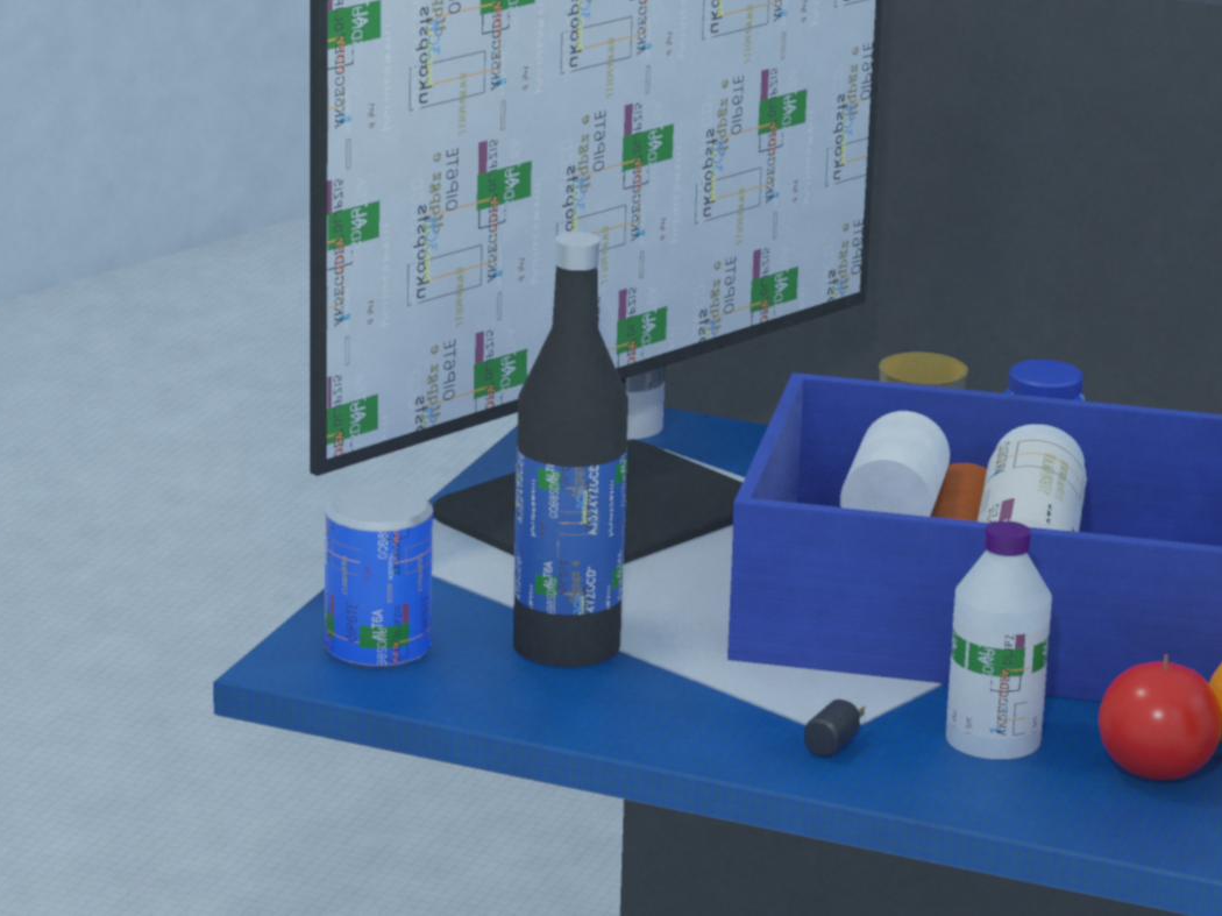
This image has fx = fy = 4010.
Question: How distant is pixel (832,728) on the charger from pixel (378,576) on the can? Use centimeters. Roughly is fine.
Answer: 33

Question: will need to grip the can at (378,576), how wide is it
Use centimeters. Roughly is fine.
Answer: 7

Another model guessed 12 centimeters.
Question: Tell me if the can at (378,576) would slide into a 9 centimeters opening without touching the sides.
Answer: yes

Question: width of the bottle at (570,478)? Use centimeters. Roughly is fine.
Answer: 8

